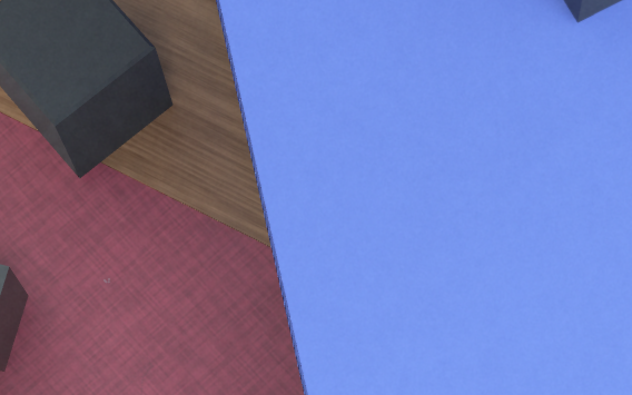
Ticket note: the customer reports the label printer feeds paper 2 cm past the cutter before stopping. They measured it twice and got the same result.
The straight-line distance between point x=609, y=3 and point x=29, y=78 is 45.6 cm.
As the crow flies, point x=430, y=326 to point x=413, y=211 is 1.4 cm.
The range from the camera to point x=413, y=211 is 24.1 cm.
